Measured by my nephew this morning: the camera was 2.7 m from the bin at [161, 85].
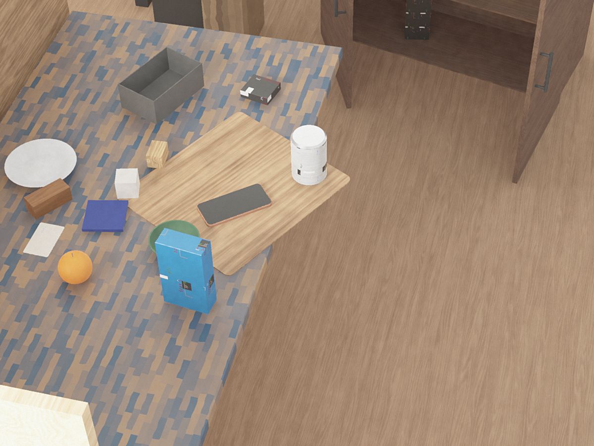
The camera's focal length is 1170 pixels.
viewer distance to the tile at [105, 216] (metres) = 2.4
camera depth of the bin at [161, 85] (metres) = 2.7
